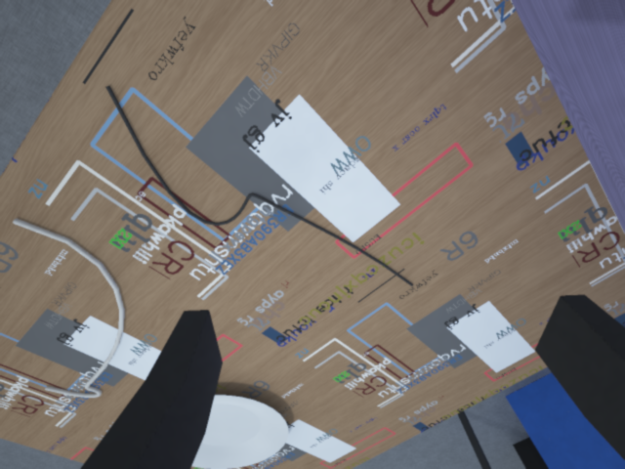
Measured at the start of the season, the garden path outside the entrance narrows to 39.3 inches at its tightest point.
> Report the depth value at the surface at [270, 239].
~15.9 inches.
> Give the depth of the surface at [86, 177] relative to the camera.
~13.7 inches.
